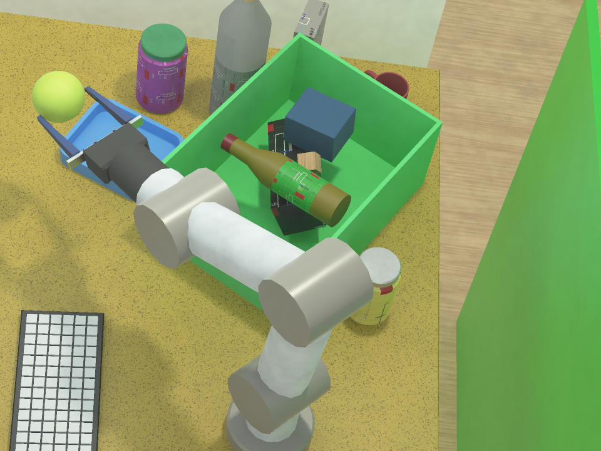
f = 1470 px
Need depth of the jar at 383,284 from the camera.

7.6 feet

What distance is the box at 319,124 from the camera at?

8 feet

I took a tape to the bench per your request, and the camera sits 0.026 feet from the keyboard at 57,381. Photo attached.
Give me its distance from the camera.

That 0.026 feet doesn't fit this picture. I'd estimate 7.5 feet.

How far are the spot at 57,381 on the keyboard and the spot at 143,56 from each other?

1.9 feet

